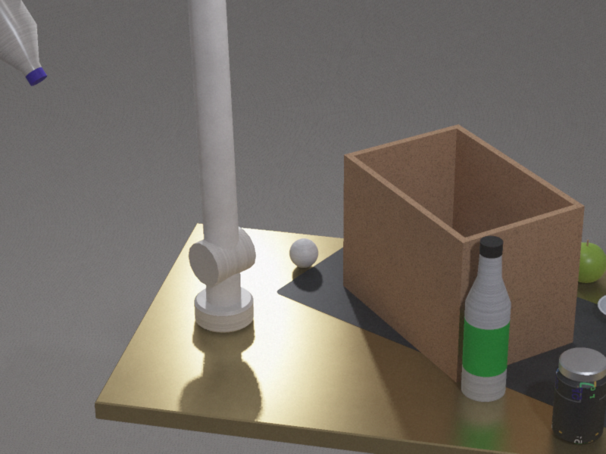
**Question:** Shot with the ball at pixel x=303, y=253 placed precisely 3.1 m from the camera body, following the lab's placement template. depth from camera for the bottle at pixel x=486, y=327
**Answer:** about 2.67 m

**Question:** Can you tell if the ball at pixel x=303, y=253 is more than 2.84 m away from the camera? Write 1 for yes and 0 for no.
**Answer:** 1

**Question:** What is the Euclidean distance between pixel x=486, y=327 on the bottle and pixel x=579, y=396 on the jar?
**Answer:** about 0.19 m

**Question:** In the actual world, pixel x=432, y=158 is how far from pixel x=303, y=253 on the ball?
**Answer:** about 0.3 m

